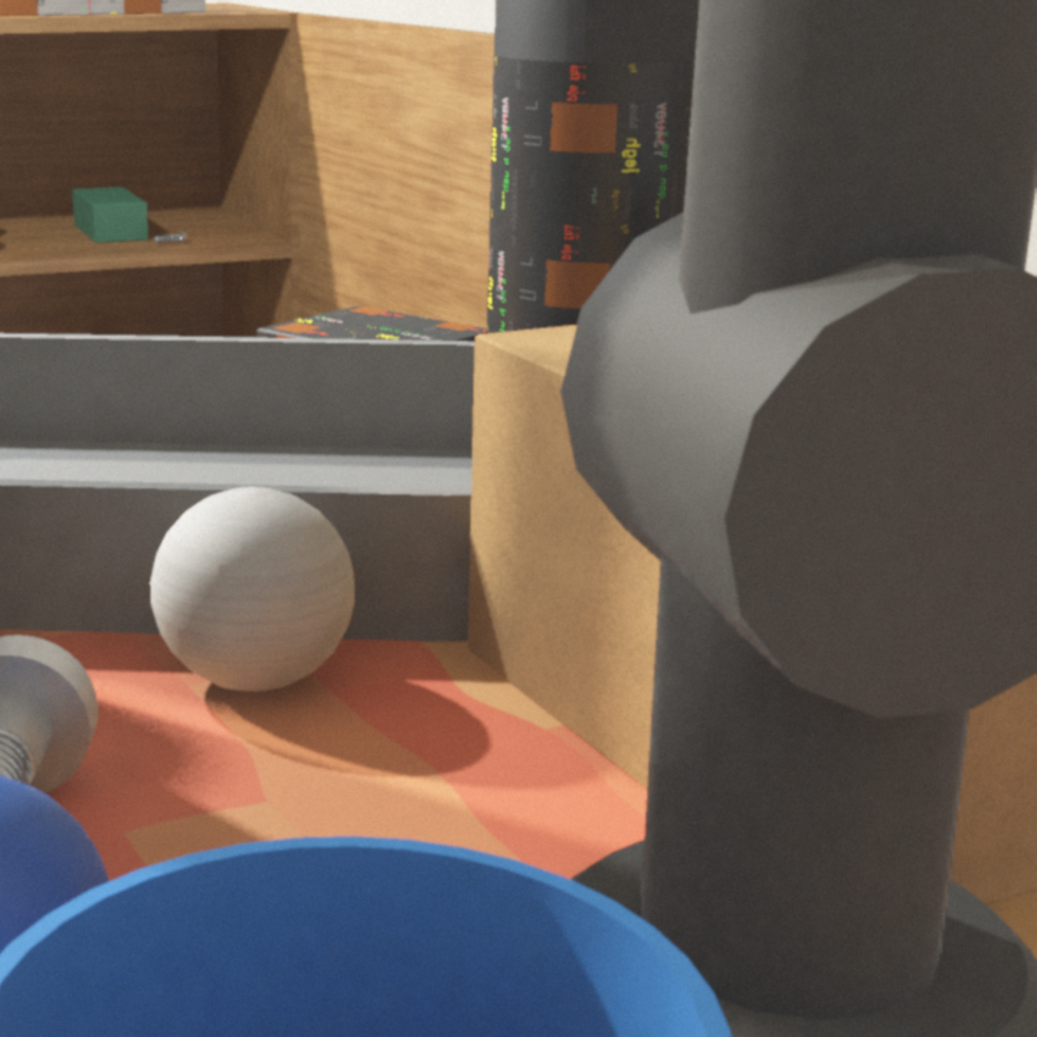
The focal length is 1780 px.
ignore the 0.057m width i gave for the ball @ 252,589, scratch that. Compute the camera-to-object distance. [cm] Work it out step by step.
Actual size ≈ 5.5 cm
Edges: (151, 589), (353, 589)
Size in pixels = 353 - 151 = 202 px
Depth = focal length × actual size / size in pixels = 1780 × 5.5 / 202 = 48.5 cm
